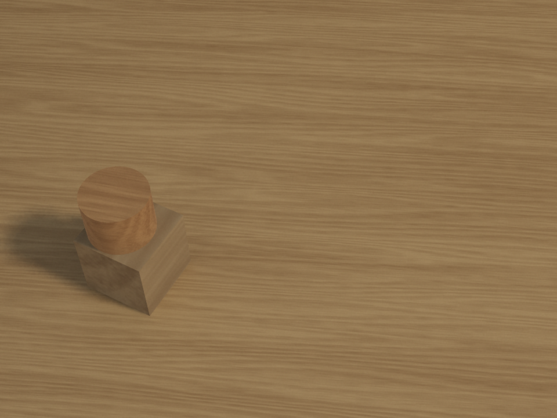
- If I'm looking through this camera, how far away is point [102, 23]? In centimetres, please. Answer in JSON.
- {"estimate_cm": 55.3}
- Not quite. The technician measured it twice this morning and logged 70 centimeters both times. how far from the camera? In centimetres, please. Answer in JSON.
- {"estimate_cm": 70}
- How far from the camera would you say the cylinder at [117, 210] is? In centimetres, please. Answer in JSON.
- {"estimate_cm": 49.8}
